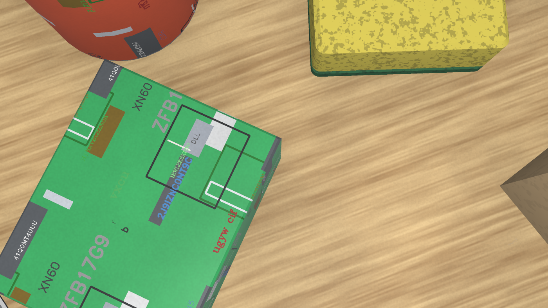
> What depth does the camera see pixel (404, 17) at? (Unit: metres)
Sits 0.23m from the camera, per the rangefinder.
0.23m.
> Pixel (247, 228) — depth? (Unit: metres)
0.244m.
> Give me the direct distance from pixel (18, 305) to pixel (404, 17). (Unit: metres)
0.207m.
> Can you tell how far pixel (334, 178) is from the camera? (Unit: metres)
0.254m.
